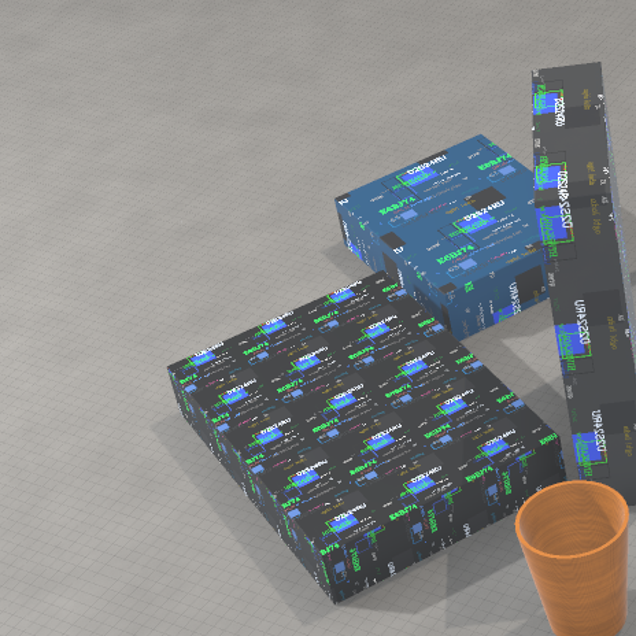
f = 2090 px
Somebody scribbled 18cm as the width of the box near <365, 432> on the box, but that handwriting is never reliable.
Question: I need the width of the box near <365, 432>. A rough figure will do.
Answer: 22cm, roughly.

